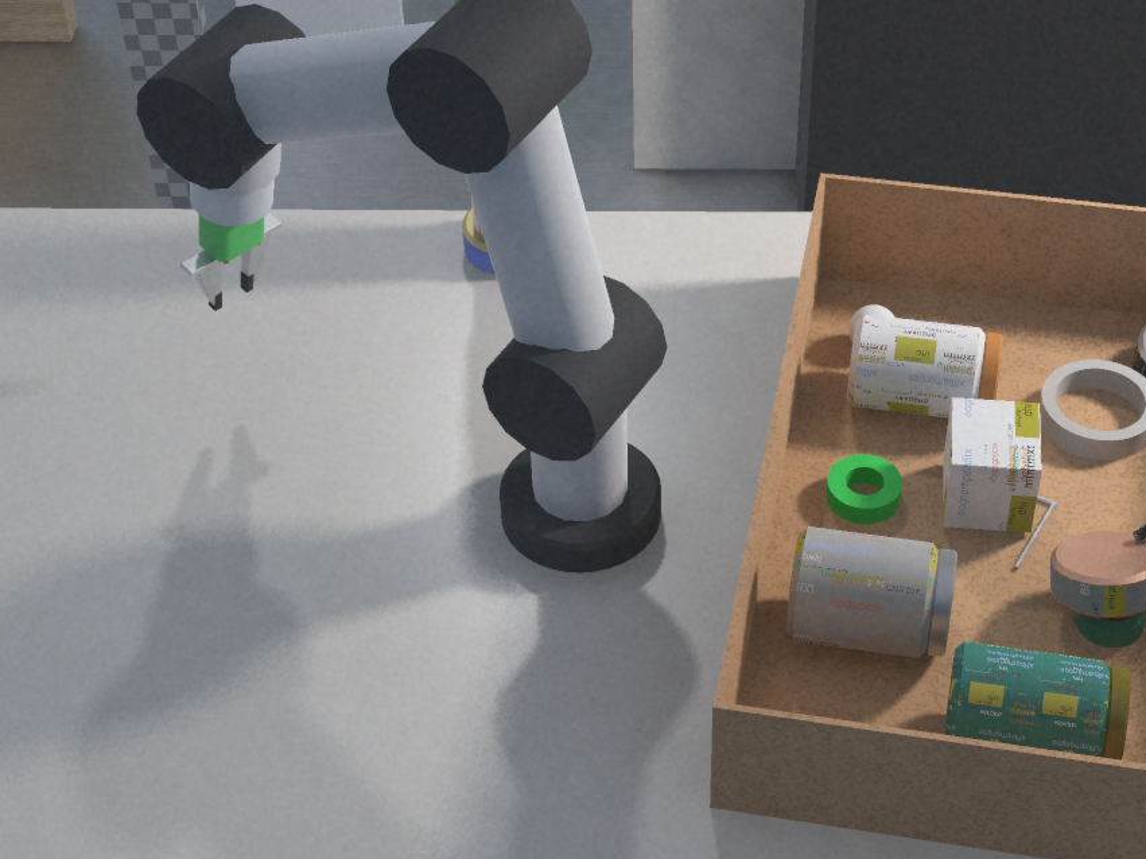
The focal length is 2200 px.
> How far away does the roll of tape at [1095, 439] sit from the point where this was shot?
The depth is 1.83 m.
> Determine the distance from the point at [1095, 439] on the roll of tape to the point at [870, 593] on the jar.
Around 0.3 m, point to point.
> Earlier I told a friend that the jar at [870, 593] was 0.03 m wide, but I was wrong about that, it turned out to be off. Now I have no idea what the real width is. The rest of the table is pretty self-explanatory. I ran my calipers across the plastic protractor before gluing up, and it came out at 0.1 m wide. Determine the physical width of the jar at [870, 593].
Close to 0.12 m.
